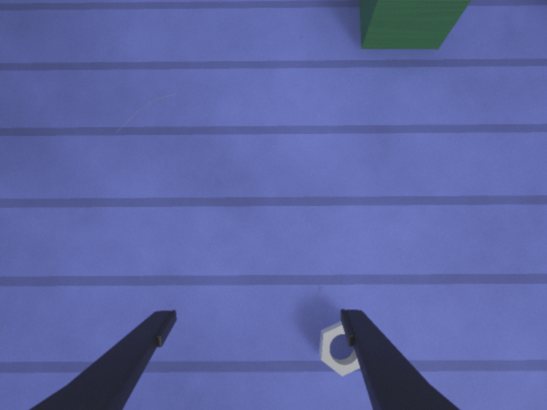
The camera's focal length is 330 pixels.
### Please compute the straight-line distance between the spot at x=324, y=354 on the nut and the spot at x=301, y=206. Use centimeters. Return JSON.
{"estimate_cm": 7}

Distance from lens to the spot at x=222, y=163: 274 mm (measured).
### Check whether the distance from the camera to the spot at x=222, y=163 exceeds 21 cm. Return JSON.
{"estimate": true}

